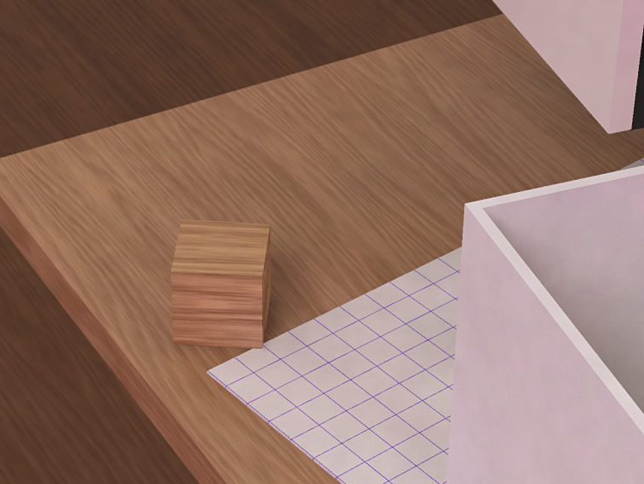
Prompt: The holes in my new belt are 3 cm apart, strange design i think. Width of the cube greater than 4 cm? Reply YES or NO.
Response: YES.

